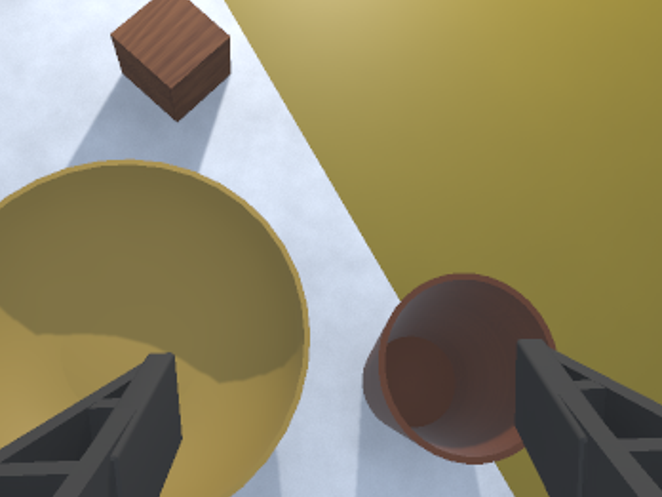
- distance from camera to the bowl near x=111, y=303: 0.404 m
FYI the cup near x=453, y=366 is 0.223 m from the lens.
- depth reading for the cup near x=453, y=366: 0.223 m
